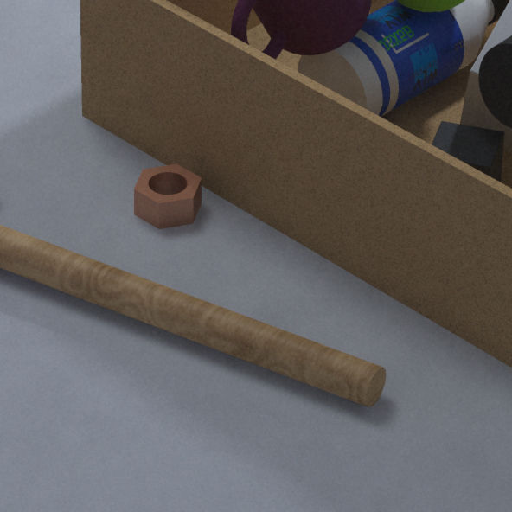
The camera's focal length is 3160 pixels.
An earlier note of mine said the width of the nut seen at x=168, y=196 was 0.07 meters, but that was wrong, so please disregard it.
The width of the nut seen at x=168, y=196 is 0.04 meters.
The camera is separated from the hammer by 1.9 meters.
